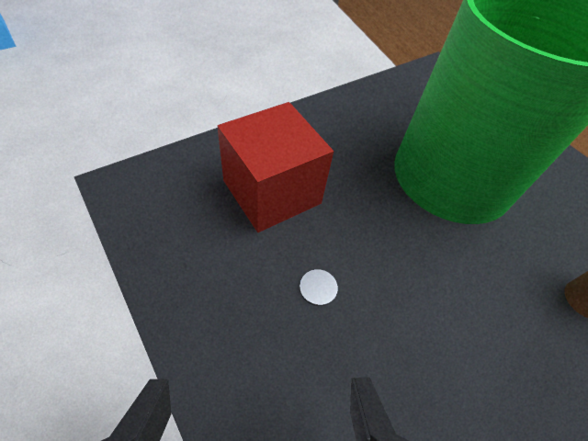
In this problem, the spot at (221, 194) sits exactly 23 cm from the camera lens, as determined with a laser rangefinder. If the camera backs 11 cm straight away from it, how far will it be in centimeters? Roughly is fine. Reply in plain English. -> That comes to 34 cm.
